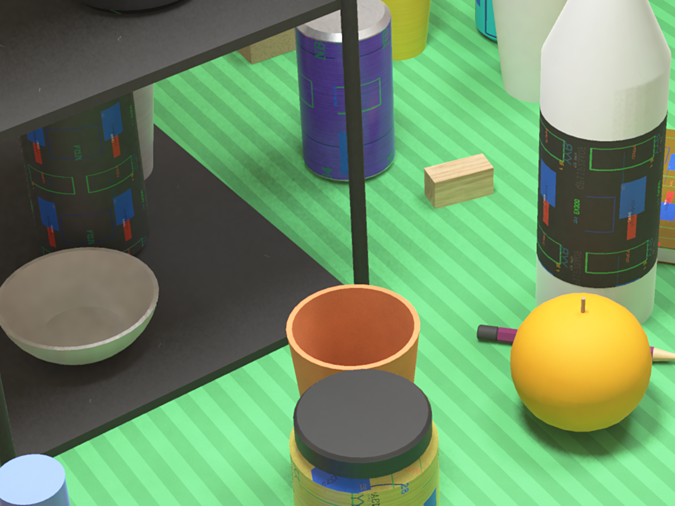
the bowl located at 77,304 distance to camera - 1.254 metres
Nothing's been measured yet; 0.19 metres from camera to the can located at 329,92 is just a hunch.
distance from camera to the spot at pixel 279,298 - 1.258 metres
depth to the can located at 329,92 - 1.321 metres
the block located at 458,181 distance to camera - 1.334 metres
